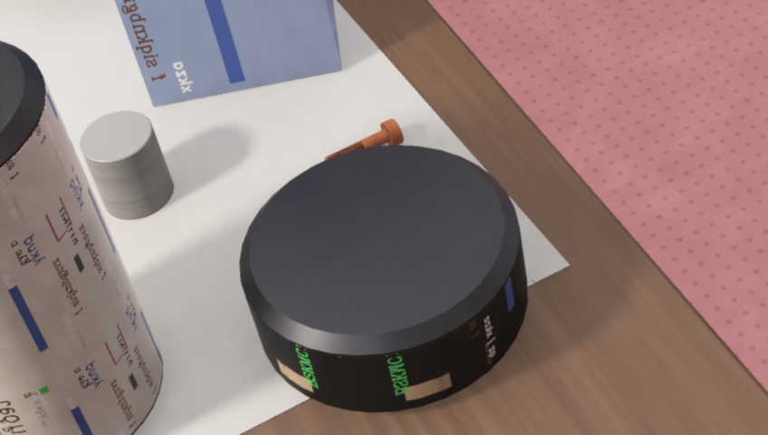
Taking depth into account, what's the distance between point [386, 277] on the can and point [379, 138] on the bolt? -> 10 centimetres
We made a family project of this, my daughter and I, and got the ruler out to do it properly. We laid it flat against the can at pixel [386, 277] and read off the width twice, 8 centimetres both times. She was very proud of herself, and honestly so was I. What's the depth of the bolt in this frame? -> 50 centimetres
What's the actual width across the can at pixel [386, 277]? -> 8 centimetres
